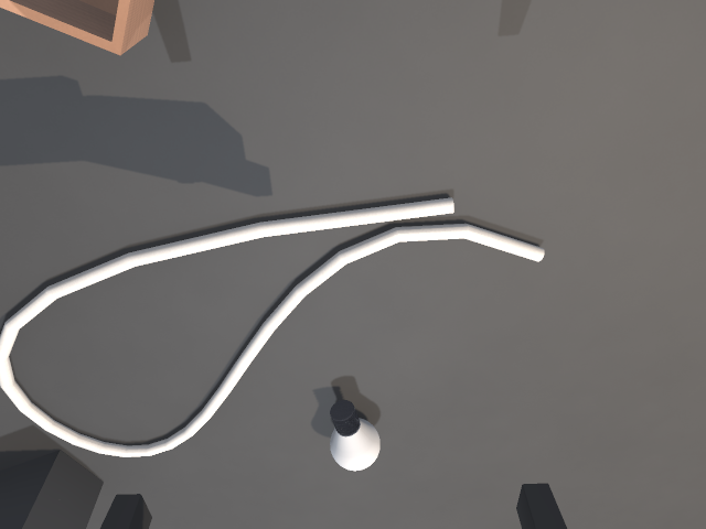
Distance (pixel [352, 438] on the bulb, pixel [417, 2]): 21 centimeters
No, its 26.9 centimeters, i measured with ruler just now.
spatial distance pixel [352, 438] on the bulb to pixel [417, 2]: 26.9 centimeters
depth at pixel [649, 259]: 30.9 centimeters
